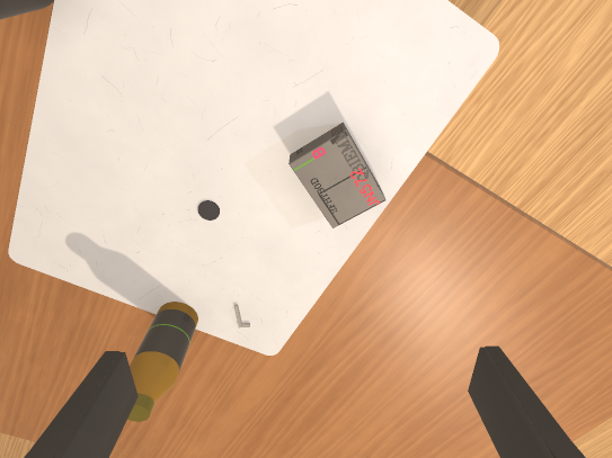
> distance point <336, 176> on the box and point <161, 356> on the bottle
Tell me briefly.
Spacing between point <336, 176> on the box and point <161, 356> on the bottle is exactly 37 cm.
From what you told me, 37 cm.
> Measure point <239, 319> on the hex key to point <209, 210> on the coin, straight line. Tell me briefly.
Straight line: 22 cm.
